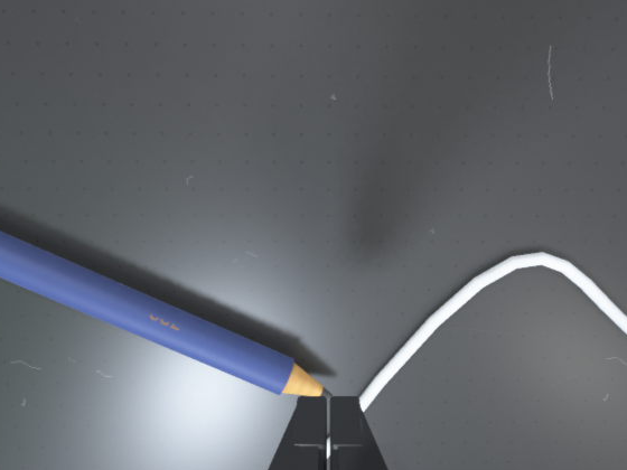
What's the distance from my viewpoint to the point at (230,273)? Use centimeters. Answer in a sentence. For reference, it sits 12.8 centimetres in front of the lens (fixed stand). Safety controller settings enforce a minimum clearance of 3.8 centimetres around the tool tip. That's 12.8 centimetres.
